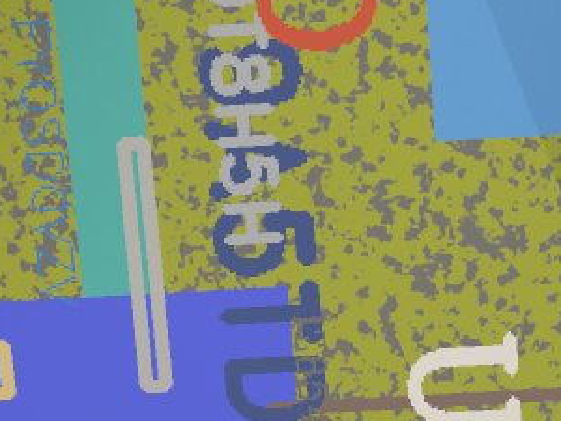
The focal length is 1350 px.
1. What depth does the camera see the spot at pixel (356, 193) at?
roughly 147 mm
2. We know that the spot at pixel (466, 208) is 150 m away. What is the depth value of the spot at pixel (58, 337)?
roughly 154 mm
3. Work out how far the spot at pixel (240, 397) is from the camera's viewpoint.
roughly 154 mm
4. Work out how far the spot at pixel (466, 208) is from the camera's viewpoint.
About 146 mm, going by the photo. Is 150 m a typo?
